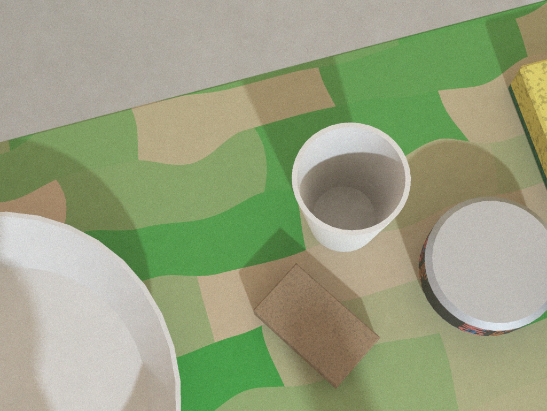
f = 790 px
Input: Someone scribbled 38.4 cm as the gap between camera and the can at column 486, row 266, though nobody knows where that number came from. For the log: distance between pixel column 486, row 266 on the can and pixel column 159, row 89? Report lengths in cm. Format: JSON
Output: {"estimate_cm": 98.9}
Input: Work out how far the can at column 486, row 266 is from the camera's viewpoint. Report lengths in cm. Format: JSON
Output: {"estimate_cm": 48.6}
